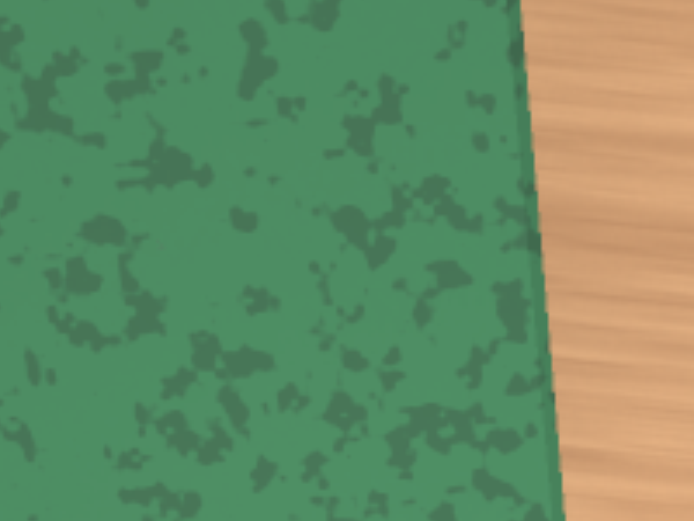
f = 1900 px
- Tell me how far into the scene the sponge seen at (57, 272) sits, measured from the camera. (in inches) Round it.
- 6 in
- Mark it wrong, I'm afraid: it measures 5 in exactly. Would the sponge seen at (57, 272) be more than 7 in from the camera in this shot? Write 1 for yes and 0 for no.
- 0
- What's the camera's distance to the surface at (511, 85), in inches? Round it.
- 5 in
